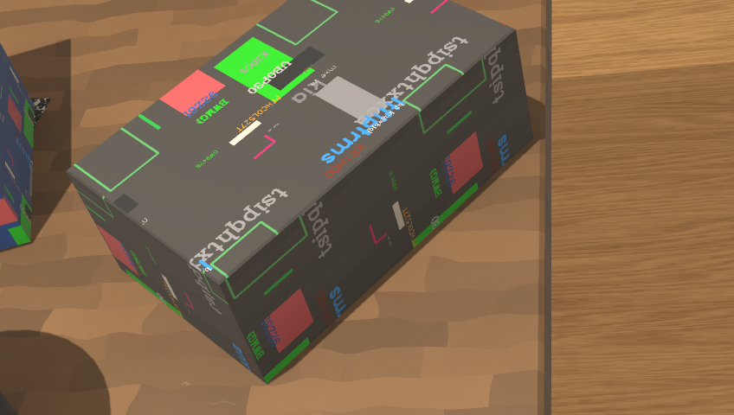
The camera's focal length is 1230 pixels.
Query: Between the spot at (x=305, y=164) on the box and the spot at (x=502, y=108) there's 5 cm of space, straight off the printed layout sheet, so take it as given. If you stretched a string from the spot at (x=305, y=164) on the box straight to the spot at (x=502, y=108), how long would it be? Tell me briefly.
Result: Using the given value, 5 cm.
